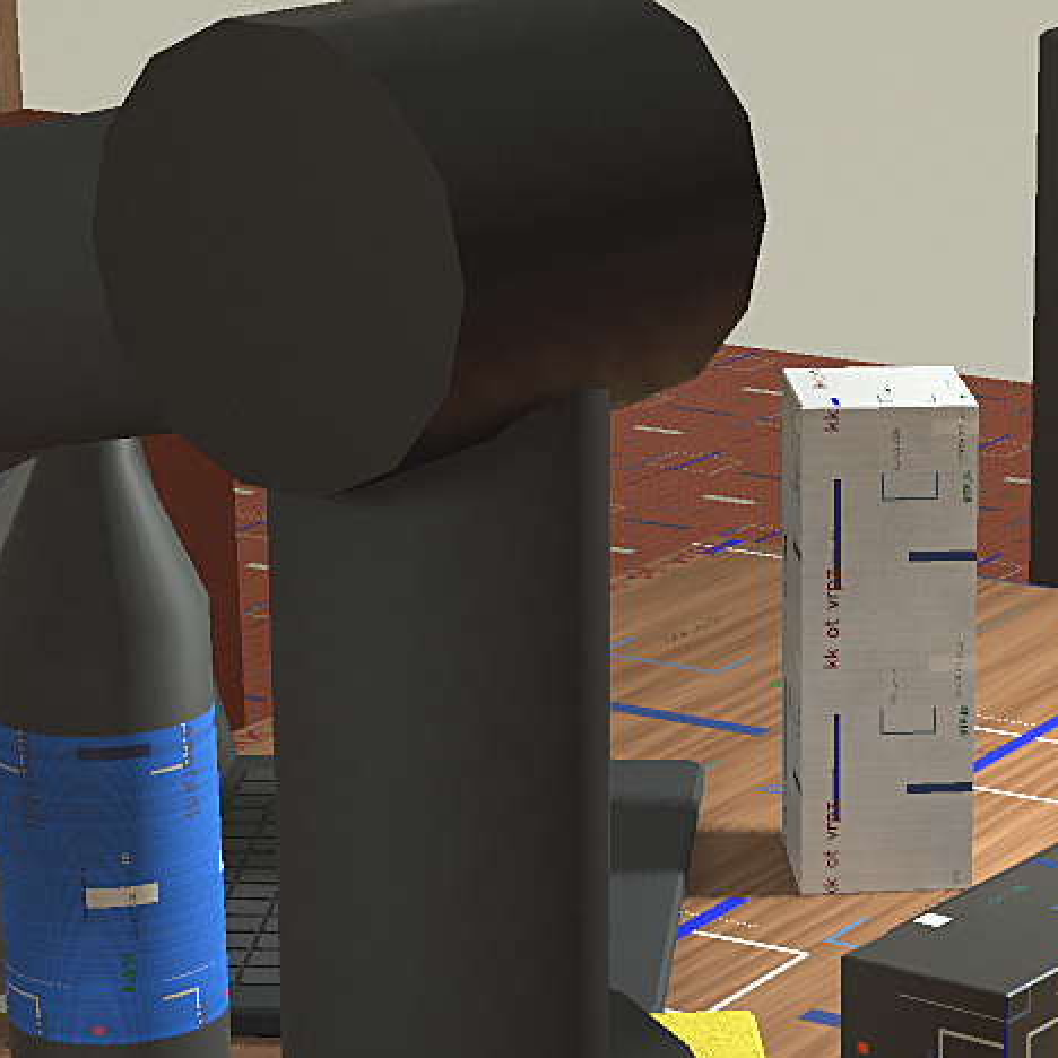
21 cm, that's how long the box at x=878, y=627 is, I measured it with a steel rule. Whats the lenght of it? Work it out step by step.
Actual size ~ 21.0 cm (as stated)
So the length is 21.0 cm.
